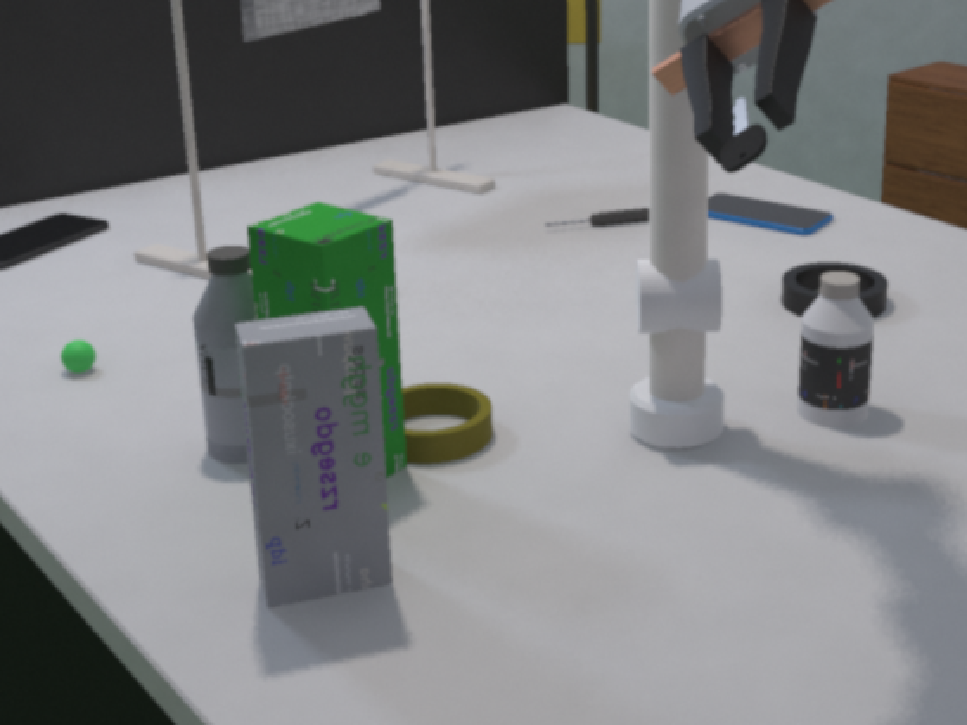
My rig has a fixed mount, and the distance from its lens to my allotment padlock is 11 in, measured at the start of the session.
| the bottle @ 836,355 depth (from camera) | 45 in |
